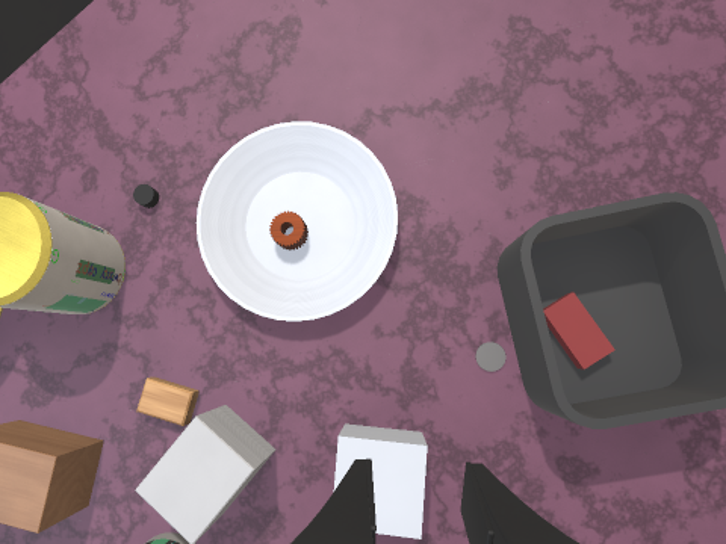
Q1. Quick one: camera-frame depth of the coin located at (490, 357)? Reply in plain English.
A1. Approximately 43 cm.

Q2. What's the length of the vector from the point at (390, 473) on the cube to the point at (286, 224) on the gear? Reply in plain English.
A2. I get 19 cm.

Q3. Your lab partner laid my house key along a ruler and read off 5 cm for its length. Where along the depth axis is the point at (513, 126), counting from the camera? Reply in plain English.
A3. It's 45 cm away.

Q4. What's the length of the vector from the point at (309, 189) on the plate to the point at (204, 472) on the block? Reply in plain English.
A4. 22 cm or so.

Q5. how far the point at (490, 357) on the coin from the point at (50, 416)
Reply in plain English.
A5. ~35 cm

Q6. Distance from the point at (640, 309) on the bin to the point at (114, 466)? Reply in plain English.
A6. About 41 cm, straight-line.

